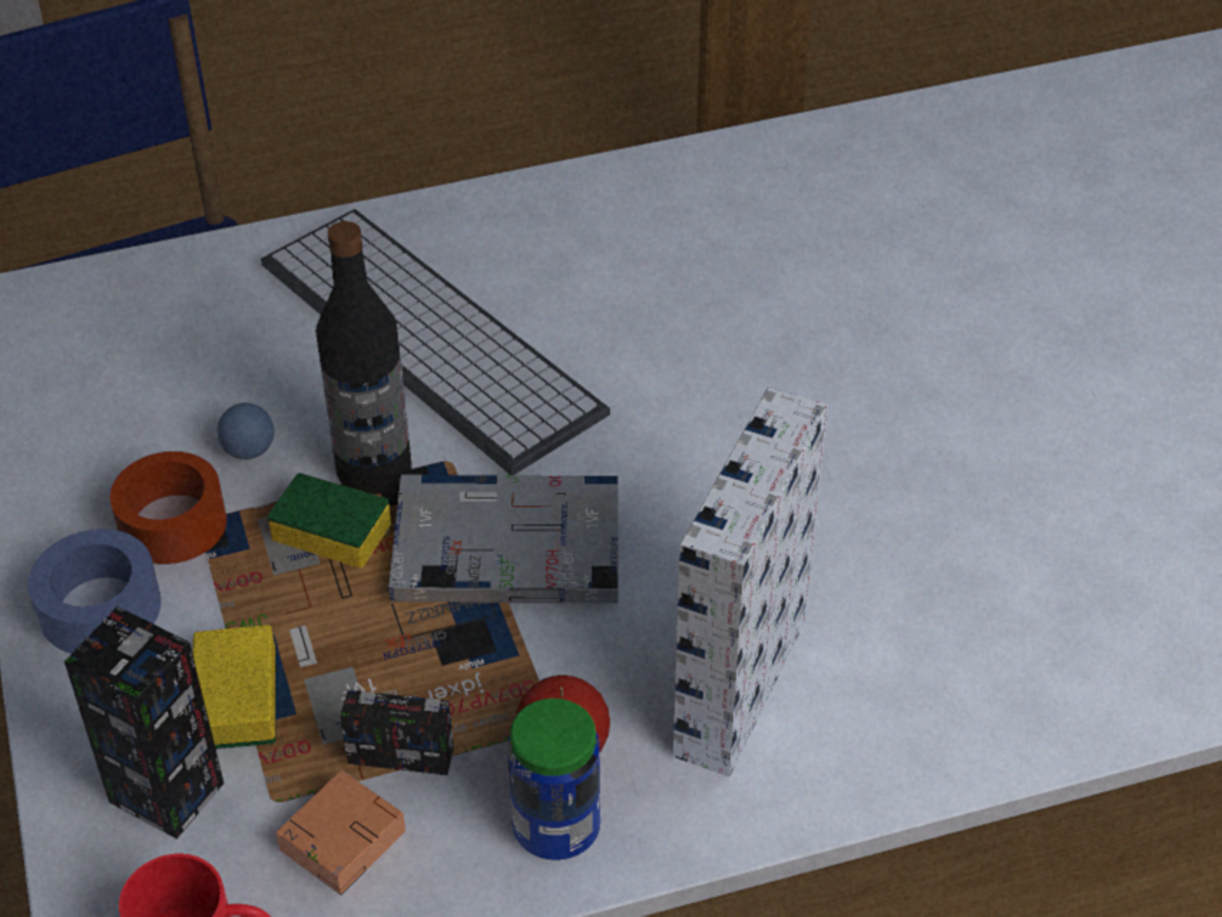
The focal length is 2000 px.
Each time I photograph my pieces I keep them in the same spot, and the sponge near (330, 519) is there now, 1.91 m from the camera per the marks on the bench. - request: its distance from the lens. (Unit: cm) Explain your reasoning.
Distance ≈ 191.0 cm (given)
So the depth is 191.0 cm.
